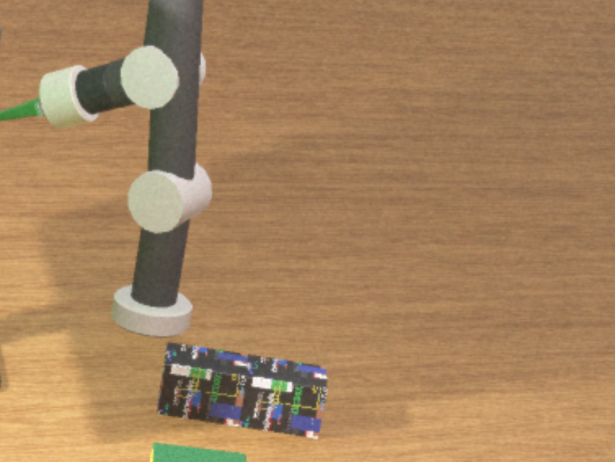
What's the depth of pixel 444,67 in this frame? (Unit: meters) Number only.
4.58
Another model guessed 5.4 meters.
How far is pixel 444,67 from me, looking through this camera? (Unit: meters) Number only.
4.58
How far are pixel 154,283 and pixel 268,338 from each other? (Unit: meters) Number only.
0.18
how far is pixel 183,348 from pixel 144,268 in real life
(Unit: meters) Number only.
0.22
